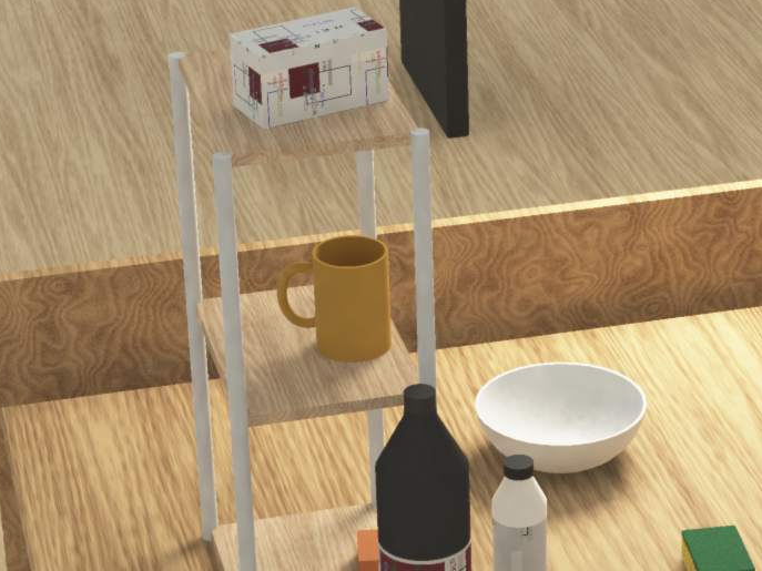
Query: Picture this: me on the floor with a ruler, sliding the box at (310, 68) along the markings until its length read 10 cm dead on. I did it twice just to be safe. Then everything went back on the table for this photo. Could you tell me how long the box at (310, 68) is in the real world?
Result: 10 cm
